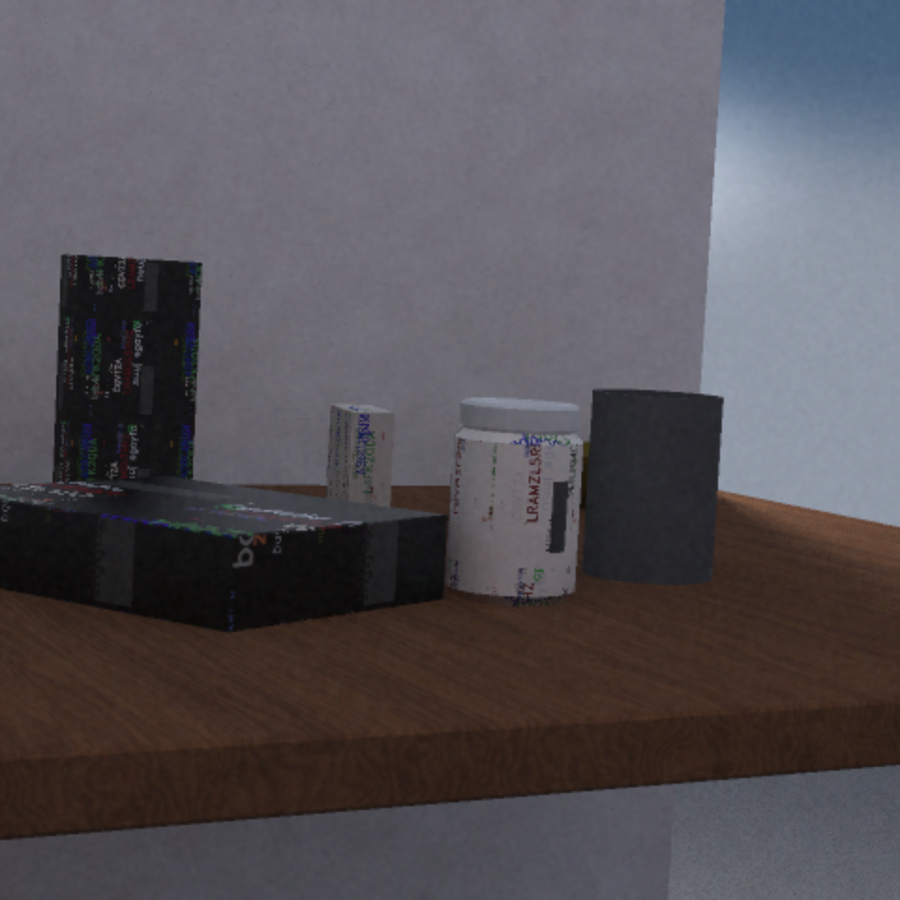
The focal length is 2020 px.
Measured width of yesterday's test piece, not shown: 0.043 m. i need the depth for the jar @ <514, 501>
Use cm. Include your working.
Real size ~ 6.9 cm
Endpoints: (450, 498), (579, 505)
Size in pixels = sqrt((579 - 450)**2 + (505 - 498)**2) = 129 px
Depth = focal length * real size / size in pixels = 2020 * 6.9 / 129 = 108.0 cm
